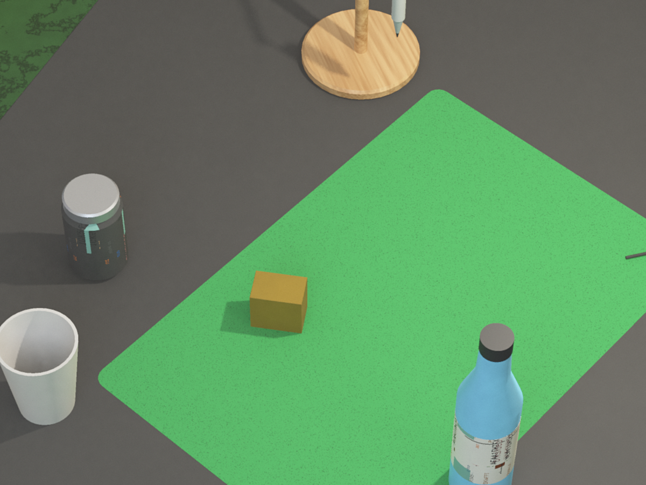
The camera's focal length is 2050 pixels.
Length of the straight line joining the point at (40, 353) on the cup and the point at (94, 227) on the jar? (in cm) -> 14
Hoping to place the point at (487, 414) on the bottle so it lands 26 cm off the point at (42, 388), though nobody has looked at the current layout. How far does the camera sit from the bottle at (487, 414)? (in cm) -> 183
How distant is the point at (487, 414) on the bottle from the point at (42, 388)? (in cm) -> 42
